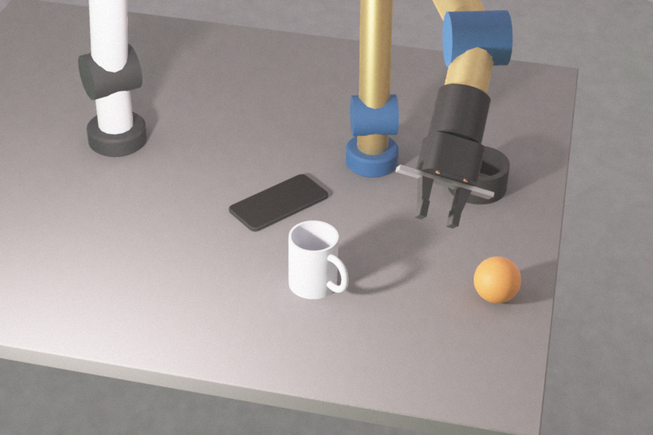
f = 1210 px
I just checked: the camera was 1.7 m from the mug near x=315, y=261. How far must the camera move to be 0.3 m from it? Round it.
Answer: That would be 1.4 m.
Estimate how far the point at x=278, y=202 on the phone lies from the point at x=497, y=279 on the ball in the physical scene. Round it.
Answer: It comes to 0.4 m.
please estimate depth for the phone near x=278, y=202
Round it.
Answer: The depth is 1.9 m.
